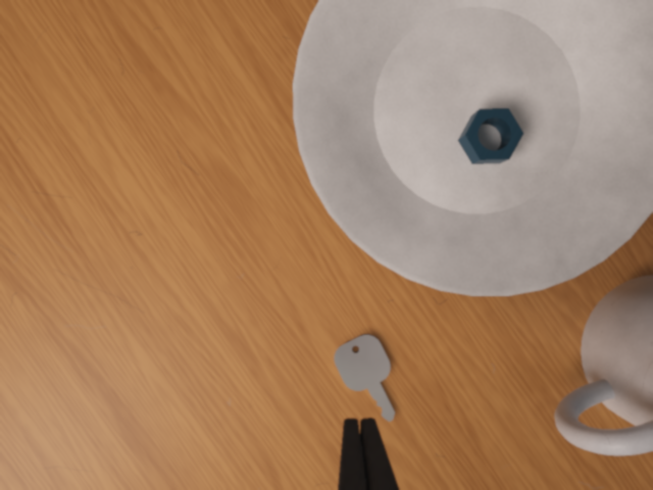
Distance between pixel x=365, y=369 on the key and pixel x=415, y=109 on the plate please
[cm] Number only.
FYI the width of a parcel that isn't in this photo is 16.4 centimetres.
14
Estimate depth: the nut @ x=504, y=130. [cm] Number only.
24.1
